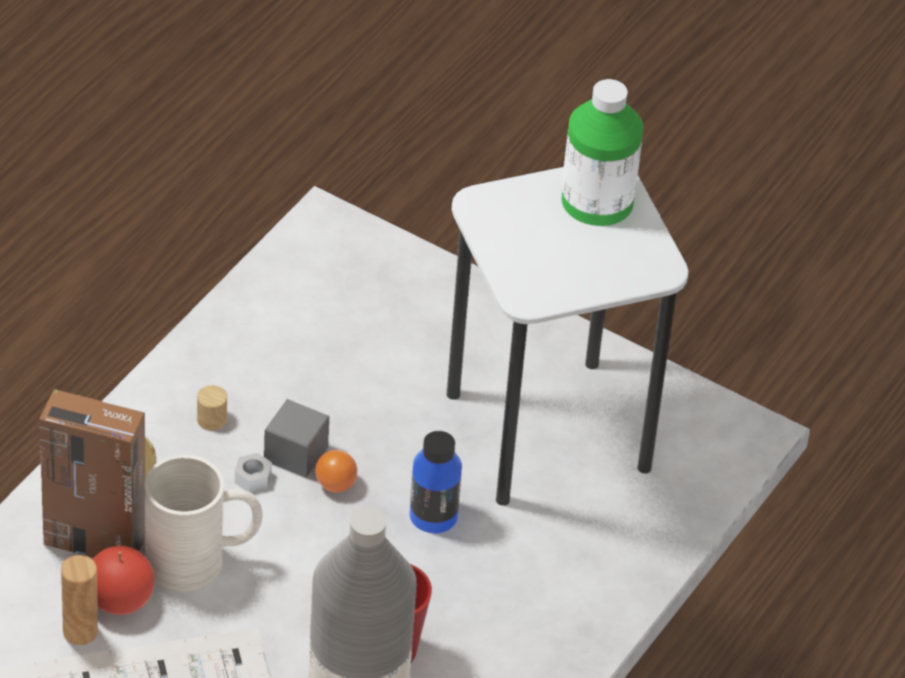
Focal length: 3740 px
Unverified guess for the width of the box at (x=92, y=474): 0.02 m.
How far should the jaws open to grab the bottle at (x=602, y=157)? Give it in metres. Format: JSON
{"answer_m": 0.07}
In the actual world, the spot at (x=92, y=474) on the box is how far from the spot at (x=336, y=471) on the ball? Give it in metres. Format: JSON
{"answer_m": 0.25}
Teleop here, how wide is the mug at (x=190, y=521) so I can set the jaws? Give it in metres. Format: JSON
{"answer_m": 0.11}
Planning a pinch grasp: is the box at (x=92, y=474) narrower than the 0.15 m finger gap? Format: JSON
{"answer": true}
